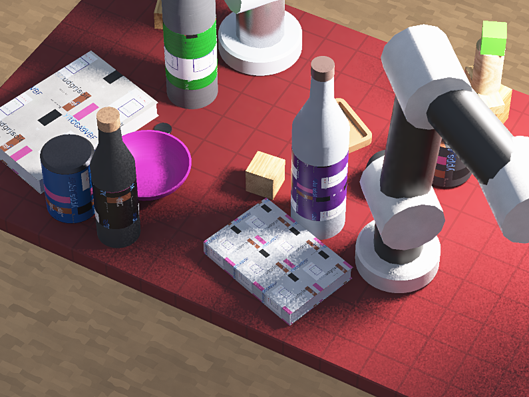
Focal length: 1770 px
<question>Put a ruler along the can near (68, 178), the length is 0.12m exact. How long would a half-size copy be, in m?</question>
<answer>0.06m</answer>
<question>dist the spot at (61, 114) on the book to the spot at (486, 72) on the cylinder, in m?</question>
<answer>0.59m</answer>
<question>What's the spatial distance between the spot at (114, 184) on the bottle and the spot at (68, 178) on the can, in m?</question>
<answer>0.08m</answer>
